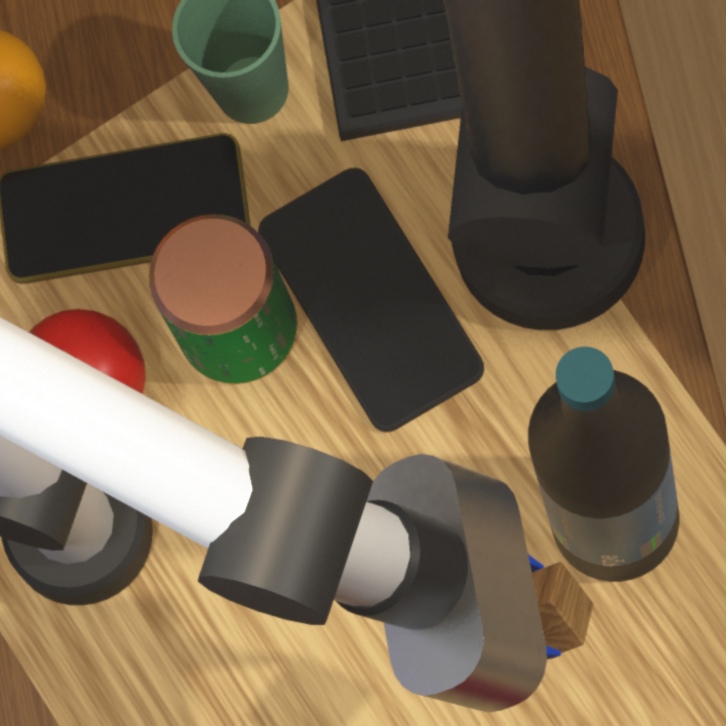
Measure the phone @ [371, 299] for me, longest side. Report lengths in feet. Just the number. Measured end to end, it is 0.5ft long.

0.5

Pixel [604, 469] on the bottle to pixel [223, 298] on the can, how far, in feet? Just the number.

0.9

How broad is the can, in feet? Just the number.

0.2

